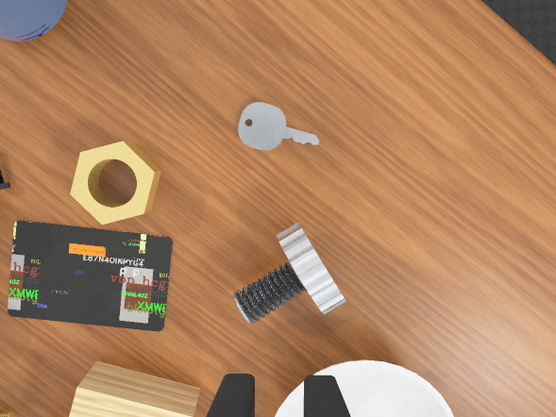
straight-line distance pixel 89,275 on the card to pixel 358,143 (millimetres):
165
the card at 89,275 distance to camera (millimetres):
317
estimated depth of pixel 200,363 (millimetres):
325
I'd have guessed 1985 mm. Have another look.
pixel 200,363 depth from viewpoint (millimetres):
325
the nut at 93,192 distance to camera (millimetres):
299
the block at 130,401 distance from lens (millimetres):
290
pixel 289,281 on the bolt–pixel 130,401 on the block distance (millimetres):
100
